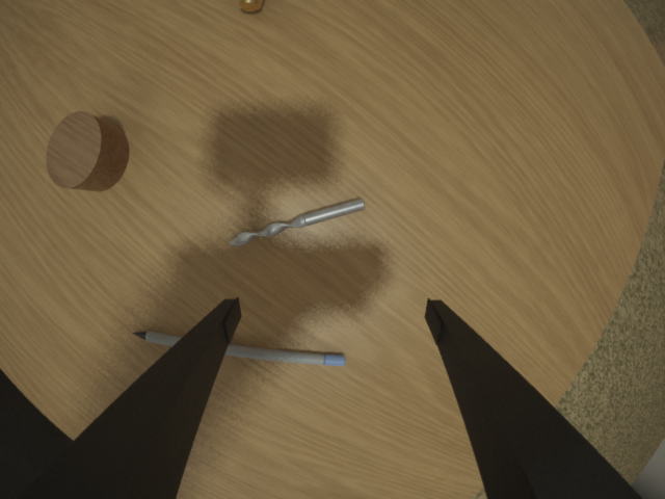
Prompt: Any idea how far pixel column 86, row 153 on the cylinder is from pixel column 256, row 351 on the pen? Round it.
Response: about 15 cm

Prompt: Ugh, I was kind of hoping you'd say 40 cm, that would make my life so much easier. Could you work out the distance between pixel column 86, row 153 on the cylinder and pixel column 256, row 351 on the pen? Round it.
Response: about 15 cm

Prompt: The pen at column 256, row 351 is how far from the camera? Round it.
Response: about 18 cm

